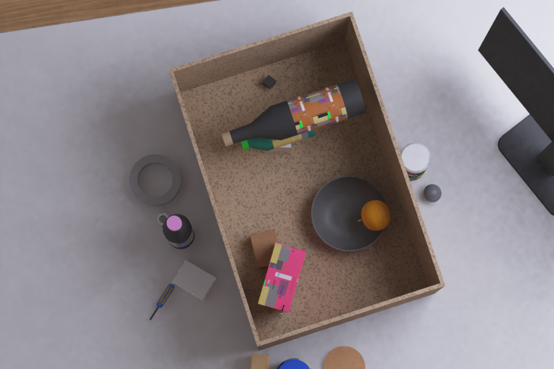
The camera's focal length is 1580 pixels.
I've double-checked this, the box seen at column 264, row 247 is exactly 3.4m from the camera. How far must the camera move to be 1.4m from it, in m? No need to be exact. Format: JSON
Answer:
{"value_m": 2}
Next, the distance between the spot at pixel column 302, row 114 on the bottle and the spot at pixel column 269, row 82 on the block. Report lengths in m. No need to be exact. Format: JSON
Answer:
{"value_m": 0.2}
